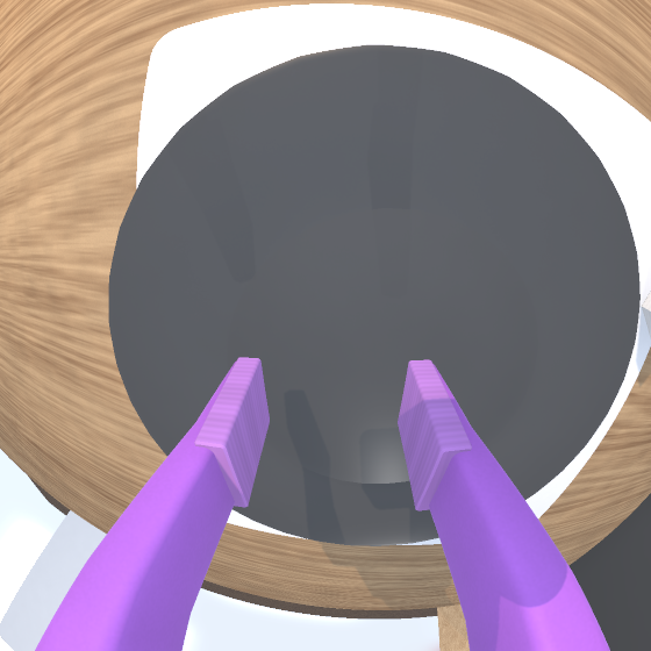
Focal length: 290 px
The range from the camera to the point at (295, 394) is 12.2 cm.
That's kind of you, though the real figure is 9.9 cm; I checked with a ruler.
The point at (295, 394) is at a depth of 9.9 cm.
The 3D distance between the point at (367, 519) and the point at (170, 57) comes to 20.9 cm.
